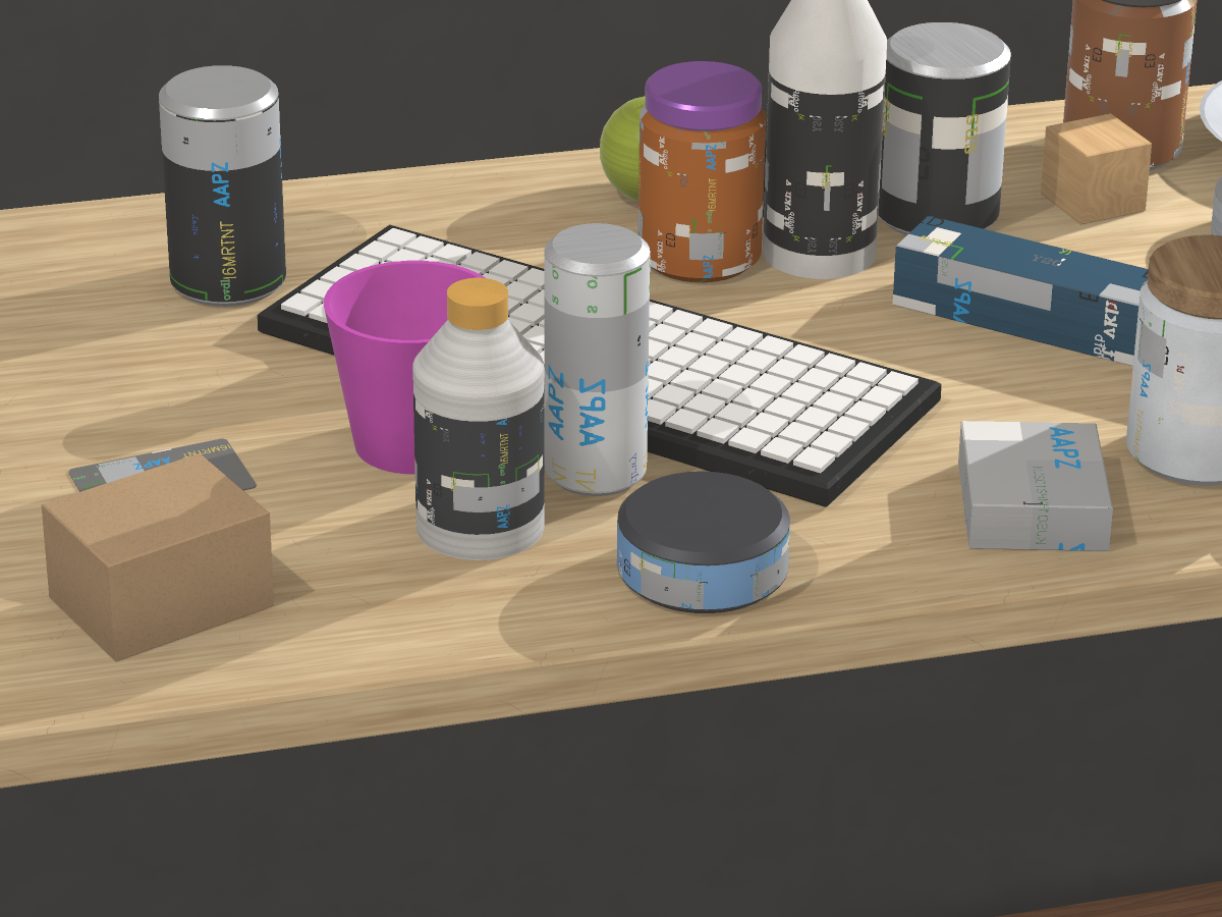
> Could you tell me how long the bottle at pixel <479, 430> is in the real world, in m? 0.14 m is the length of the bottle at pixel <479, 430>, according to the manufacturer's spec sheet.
0.14 m
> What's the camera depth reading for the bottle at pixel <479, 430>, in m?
1.69 m
